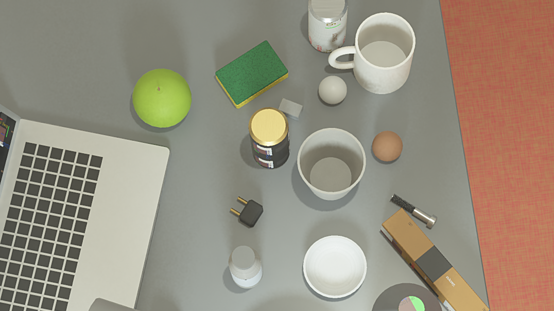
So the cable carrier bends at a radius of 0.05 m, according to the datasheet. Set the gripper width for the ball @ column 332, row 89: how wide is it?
0.04 m.
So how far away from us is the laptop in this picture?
2 m.
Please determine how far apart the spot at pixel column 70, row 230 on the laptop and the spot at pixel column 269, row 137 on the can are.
0.32 m.
